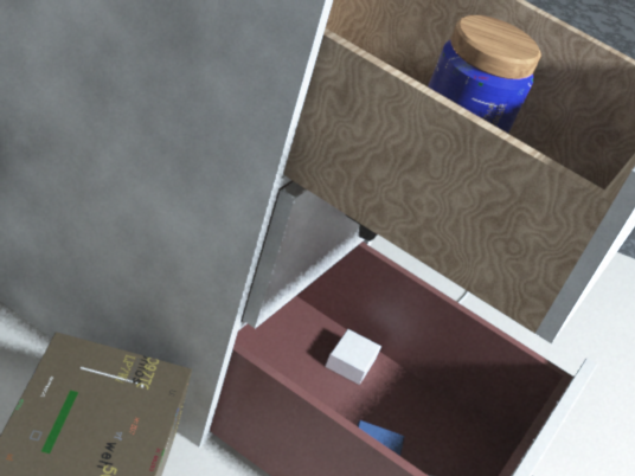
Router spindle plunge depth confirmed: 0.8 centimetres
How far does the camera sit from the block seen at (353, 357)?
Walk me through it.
Real size: about 3.8 cm
Opposite edges: (335, 347), (370, 365)
Apparent size = sqrt((370 - 335)^2 + (365 - 347)^2) = 39 px
Focal length: about 890 px
Distance = focal length * real size / apparent size = 890 * 3.8 / 39 = 86.7 cm
